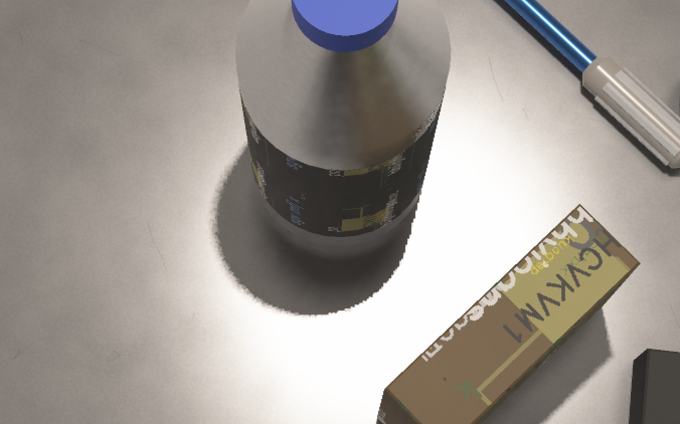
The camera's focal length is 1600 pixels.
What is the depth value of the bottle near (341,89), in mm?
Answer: Around 463 millimetres
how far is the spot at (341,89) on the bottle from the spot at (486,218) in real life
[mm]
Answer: Around 154 millimetres
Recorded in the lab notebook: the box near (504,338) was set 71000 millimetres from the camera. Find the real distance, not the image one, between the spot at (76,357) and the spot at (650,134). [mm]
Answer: Around 227 millimetres
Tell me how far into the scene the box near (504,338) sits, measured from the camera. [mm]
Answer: I think there's been a mix-up: it looks like 515 millimetres, not 71000 millimetres.
